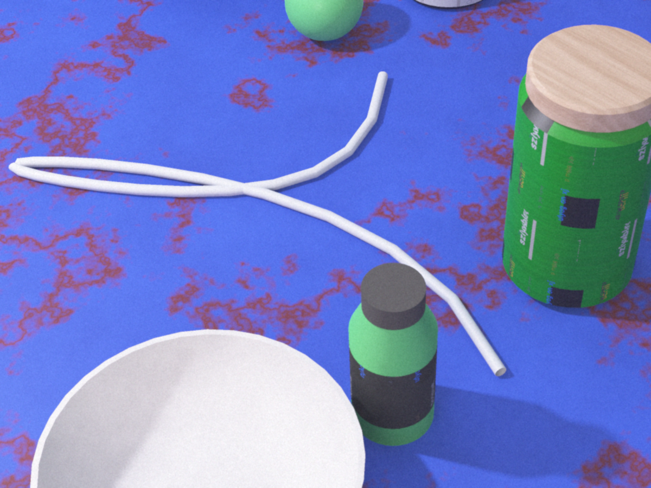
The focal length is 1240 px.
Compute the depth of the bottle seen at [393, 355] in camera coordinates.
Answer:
Approx. 574mm
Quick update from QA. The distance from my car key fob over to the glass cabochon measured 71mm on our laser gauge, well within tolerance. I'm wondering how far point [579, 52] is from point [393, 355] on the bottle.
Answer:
Approx. 175mm
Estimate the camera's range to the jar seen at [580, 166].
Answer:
Approx. 599mm
